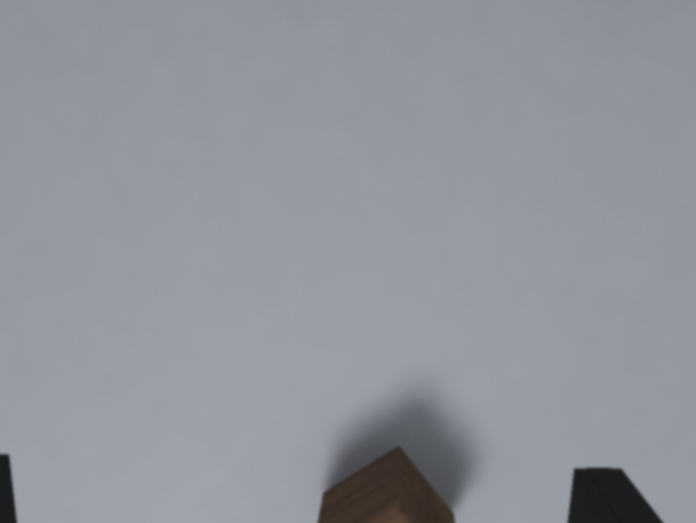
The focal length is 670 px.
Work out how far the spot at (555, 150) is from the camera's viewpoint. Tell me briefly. Maybe 258 mm.
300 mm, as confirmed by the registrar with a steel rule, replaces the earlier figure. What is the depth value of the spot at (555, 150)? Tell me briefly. 300 mm from the camera.
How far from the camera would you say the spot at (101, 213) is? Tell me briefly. 325 mm from the camera.
